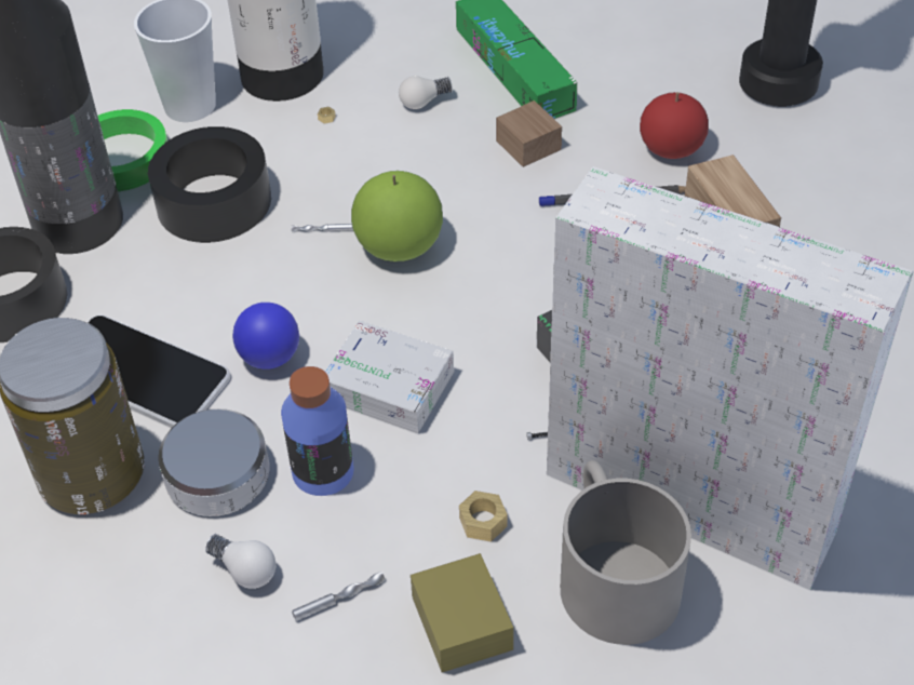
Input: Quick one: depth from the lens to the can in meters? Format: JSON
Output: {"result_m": 1.098}
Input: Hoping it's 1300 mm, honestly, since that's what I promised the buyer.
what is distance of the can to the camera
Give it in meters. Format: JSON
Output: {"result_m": 1.098}
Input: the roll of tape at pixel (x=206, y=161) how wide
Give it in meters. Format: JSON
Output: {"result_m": 0.107}
